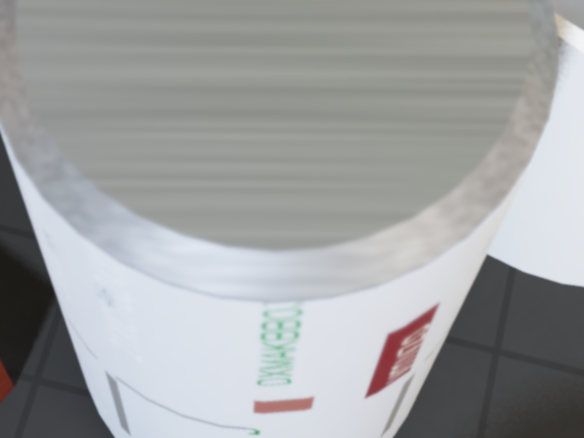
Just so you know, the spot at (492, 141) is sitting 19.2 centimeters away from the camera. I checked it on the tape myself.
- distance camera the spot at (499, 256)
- 35.3 centimeters
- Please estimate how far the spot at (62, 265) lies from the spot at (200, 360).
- 2.7 centimeters
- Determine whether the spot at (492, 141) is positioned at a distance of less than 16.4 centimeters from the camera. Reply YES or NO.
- NO
